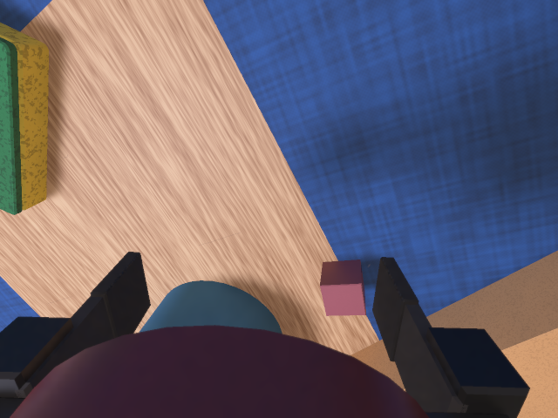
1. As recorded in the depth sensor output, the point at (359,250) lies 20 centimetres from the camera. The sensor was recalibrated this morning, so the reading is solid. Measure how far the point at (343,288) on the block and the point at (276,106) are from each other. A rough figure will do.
approx. 11 centimetres
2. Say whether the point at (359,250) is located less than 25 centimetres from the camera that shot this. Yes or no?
yes
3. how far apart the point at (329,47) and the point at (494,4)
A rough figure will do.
approx. 7 centimetres
